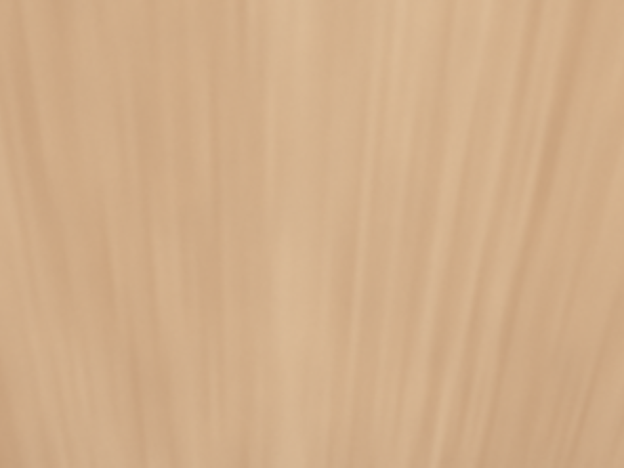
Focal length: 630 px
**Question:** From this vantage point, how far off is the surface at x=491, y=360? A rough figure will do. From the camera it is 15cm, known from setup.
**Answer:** 15cm.

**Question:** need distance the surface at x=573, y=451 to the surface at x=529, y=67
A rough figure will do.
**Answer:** ~10cm.

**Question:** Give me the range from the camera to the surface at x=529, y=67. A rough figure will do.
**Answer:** ~13cm.

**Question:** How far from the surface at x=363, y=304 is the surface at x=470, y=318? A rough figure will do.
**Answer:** ~3cm.

